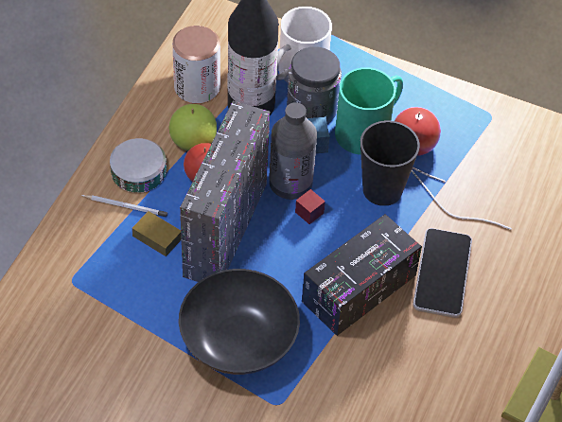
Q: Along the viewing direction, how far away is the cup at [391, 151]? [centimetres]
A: 207
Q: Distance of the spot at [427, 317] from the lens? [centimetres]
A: 197
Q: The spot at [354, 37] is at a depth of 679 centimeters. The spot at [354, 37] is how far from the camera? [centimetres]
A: 679
